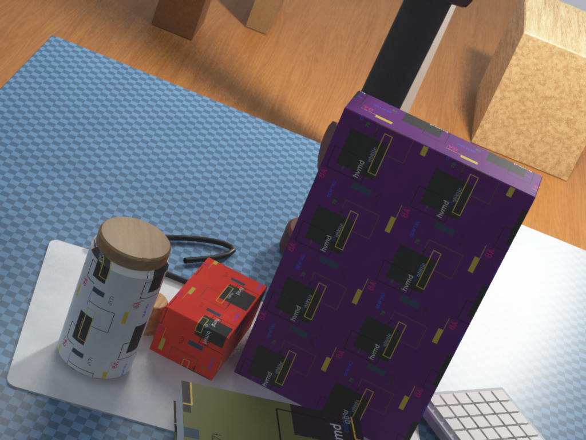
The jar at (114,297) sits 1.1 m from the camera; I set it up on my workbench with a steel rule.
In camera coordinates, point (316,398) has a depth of 1.21 m.
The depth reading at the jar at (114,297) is 1.1 m.
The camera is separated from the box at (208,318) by 1.19 m.
